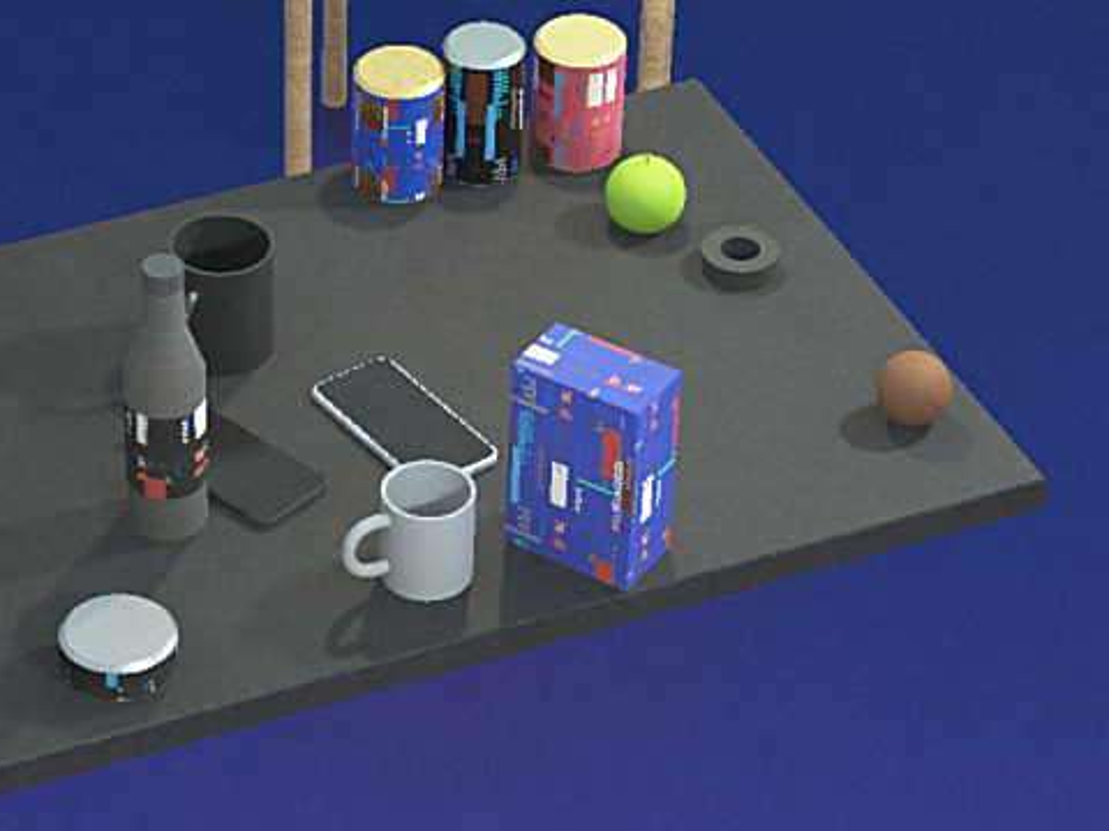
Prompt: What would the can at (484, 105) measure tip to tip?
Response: ~0.4 feet

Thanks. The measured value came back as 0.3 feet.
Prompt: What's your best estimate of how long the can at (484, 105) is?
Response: 0.3 feet

